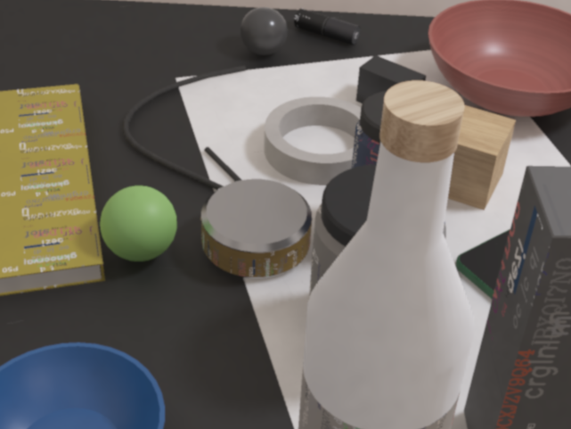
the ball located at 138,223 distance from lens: 66.3 cm.
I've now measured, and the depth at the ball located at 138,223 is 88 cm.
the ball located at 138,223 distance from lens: 88 cm.
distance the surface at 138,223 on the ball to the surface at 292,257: 15.5 cm.
